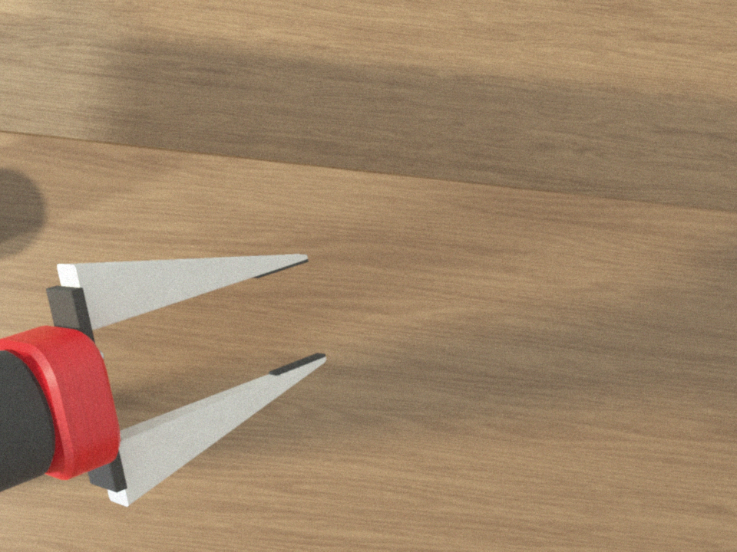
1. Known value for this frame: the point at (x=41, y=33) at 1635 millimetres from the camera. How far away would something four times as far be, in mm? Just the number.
6540
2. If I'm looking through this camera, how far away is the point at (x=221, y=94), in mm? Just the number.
1640
